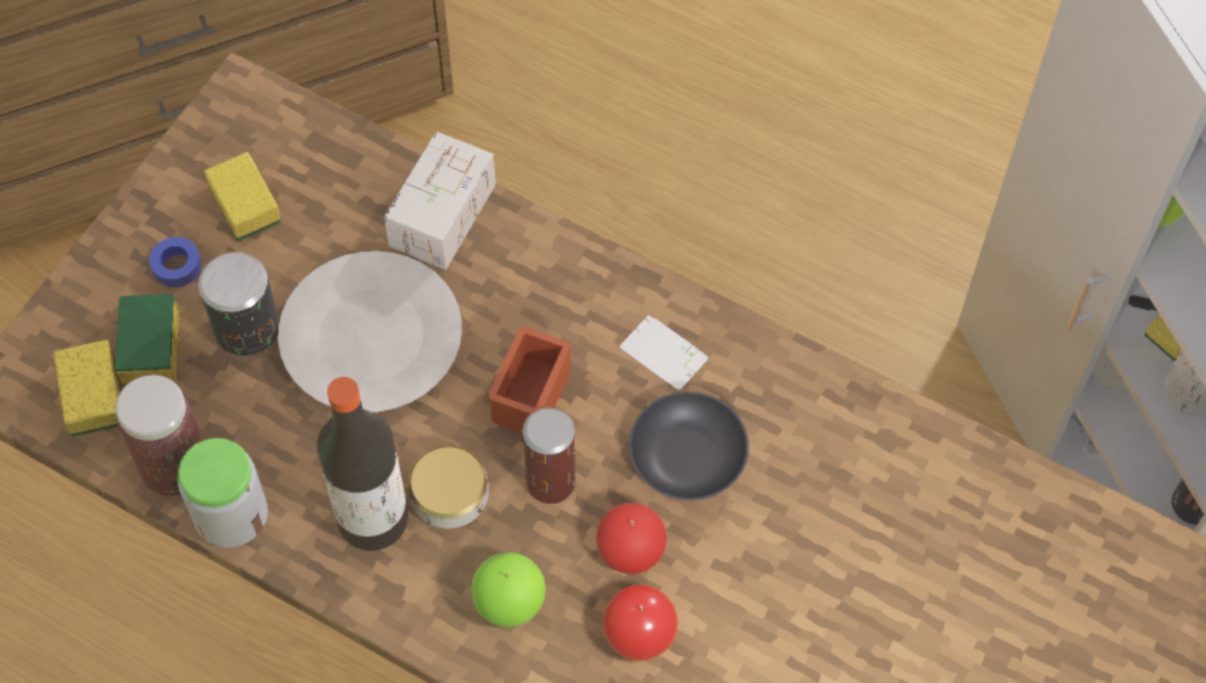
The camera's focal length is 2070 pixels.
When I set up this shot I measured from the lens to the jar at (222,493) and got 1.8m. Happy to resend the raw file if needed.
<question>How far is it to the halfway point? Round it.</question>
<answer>0.9m</answer>
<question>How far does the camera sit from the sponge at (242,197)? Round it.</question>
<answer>2m</answer>
